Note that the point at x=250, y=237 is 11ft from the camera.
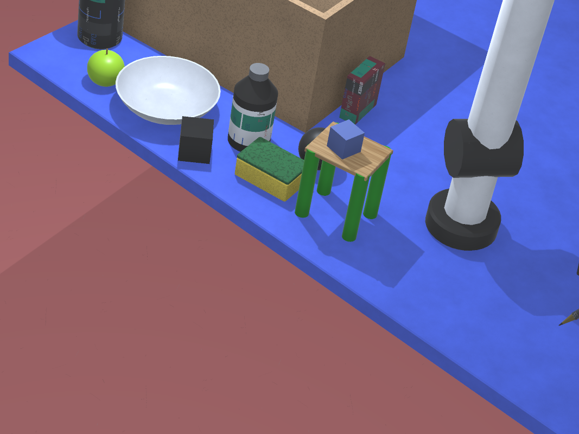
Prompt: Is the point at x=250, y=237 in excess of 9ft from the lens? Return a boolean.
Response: true

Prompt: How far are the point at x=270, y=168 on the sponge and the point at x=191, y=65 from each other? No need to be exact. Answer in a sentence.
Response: I get 1ft.

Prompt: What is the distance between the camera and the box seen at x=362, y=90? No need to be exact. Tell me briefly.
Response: 8ft.

